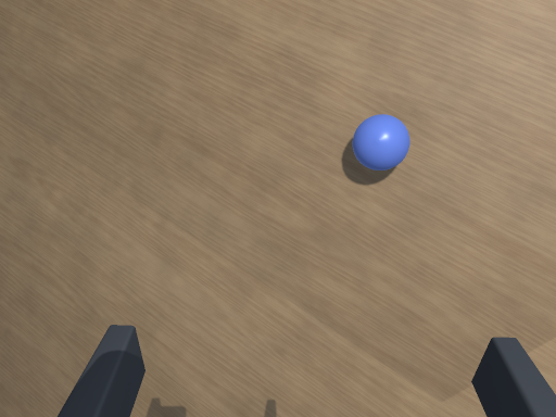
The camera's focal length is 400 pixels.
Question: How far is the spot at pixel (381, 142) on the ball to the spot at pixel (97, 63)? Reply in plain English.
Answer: roughly 414mm

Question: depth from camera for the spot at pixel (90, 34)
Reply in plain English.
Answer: 555mm.

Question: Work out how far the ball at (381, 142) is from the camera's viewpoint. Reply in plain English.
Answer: It's 382mm away.

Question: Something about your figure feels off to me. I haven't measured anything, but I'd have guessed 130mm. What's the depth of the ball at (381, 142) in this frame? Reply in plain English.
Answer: 382mm.

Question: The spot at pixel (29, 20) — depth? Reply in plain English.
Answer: 590mm.

